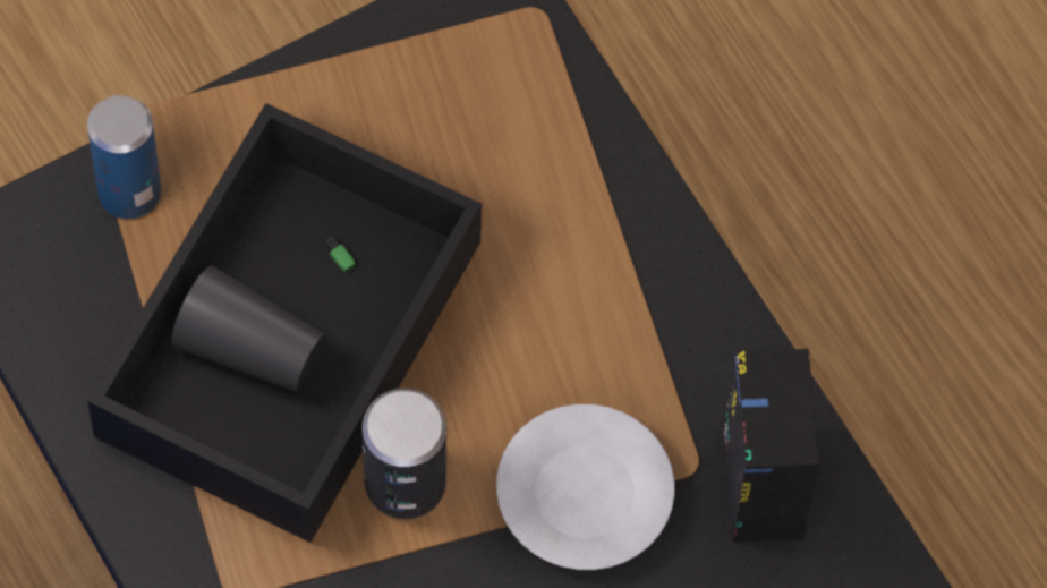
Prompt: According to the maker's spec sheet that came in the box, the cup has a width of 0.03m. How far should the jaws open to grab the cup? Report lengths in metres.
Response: 0.03

